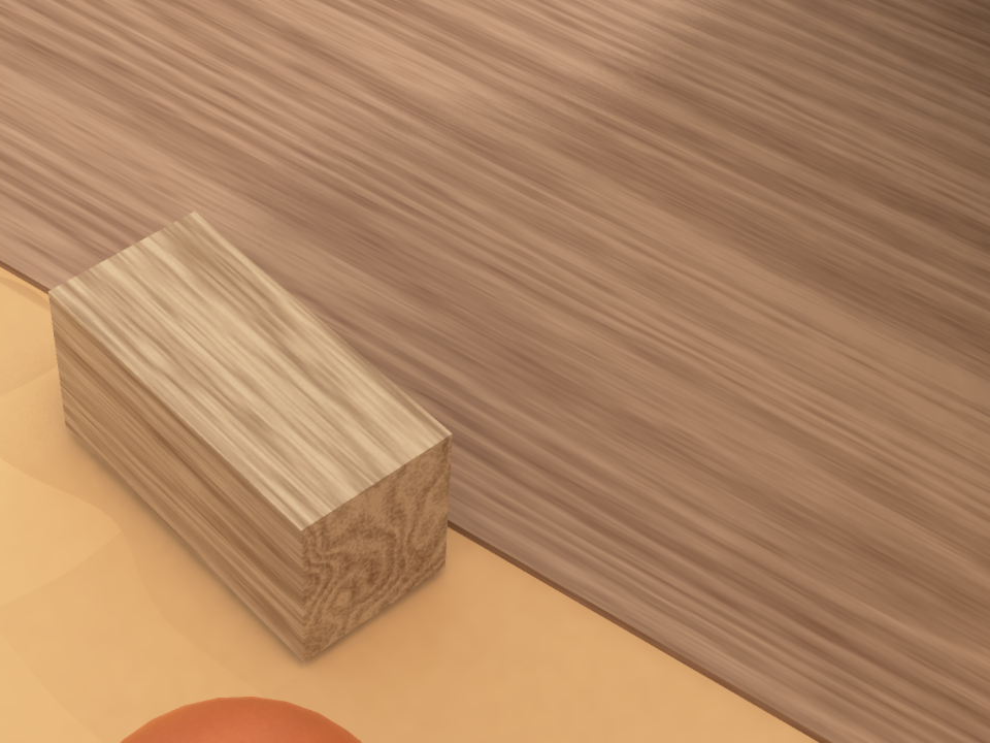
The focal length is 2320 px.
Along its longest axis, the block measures 8 centimeters.
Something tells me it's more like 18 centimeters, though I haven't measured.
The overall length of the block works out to 8 centimeters.
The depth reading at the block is 40 centimeters.
